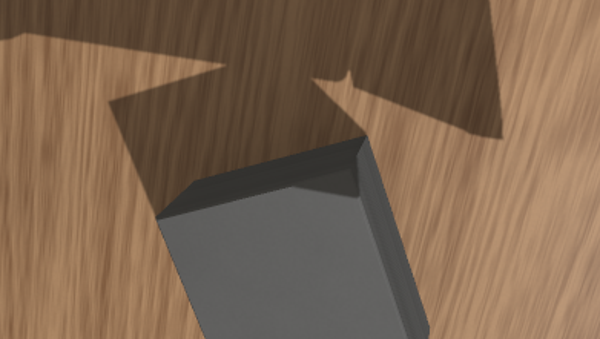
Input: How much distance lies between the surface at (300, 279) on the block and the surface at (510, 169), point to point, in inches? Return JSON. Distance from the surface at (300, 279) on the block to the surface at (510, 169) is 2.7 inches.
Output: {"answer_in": 2.7}
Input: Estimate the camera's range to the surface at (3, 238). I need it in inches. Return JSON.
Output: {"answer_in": 10}
